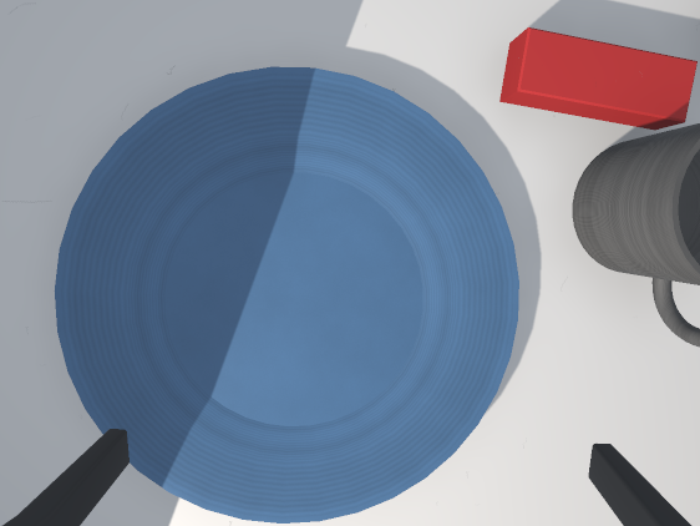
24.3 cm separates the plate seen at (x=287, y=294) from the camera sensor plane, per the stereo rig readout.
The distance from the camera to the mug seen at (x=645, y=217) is 20.3 cm.
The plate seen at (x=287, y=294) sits 24.3 cm from the camera.
